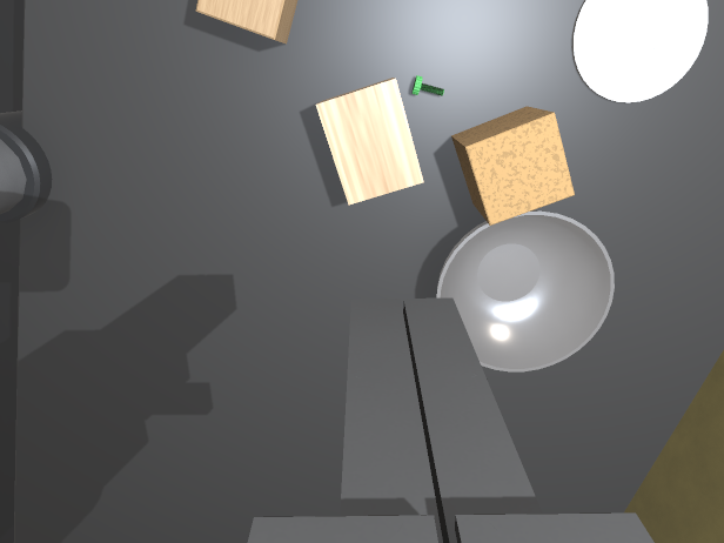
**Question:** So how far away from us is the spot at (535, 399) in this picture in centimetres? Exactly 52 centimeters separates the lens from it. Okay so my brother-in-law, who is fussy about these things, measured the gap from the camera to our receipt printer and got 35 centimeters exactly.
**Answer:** 52 centimeters.

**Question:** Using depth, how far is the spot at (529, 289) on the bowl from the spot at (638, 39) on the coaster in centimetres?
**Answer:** 22.2 centimeters.

